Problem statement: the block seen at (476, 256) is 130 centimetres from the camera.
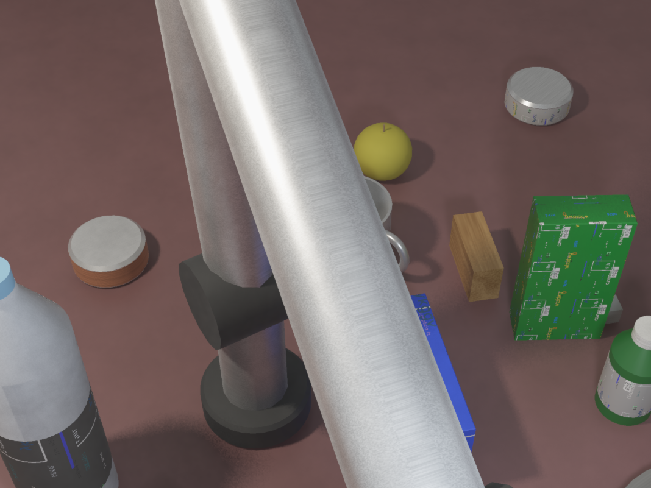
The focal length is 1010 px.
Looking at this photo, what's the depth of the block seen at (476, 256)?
130 centimetres
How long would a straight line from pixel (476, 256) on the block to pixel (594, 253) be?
approximately 17.9 centimetres
